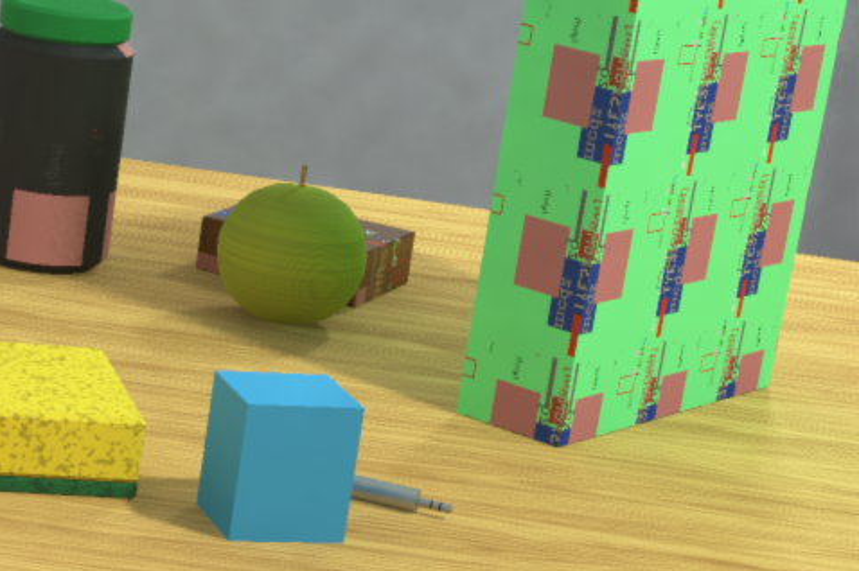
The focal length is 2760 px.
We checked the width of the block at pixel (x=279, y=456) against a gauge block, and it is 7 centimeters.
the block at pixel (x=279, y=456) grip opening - 7 centimeters
